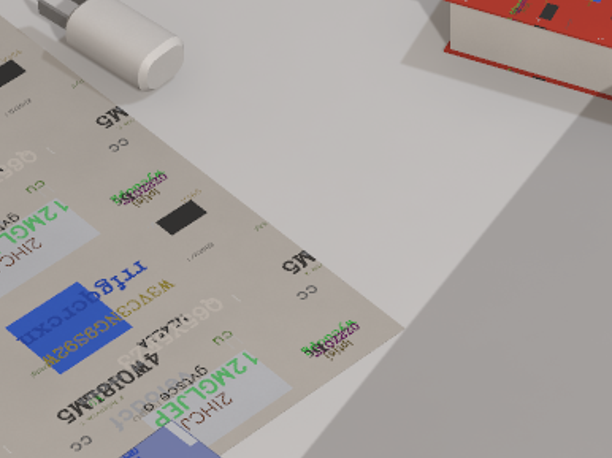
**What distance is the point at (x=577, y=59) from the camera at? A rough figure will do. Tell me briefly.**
Around 1.3 m.

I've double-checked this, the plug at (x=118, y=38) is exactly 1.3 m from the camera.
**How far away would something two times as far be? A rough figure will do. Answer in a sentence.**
That comes to 2.6 m.

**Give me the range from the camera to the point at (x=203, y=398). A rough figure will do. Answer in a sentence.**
That's 1.2 m.

